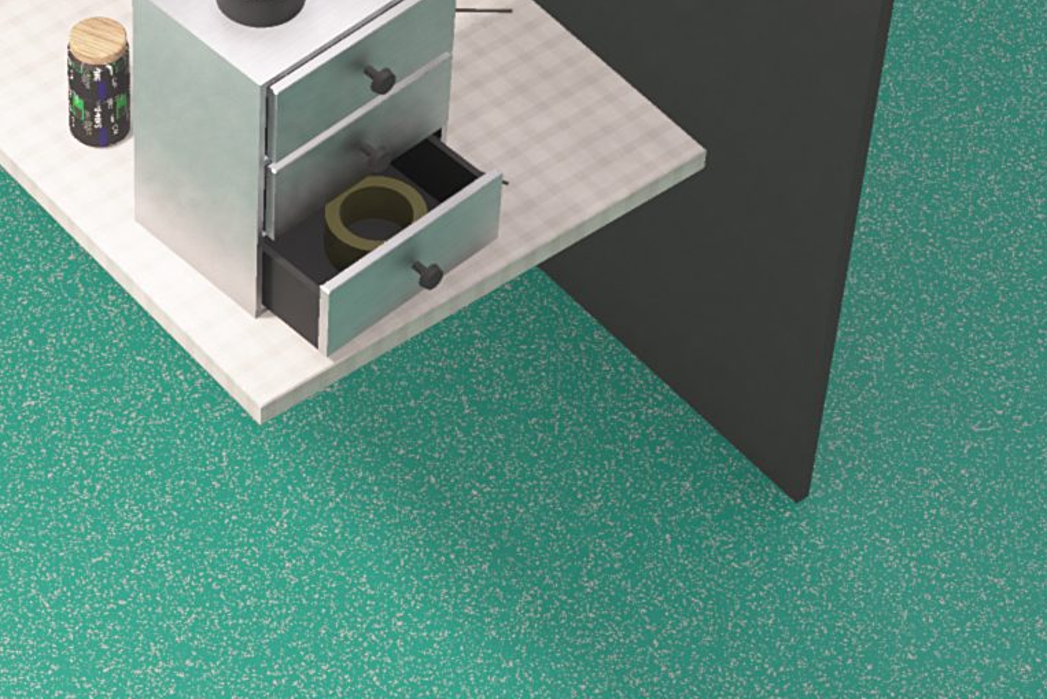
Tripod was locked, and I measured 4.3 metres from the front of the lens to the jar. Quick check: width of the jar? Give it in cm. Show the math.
Distance from the camera ~ 430.0 cm, as given
Edge pixels: (67, 82), (129, 82)
Size in pixels = 129 - 67 = 62 px
Focal length ~ 4150 px
Physical size = distance from the camera * size in pixels / focal length = 430.0 * 62 / 4150 = 6.4 cm
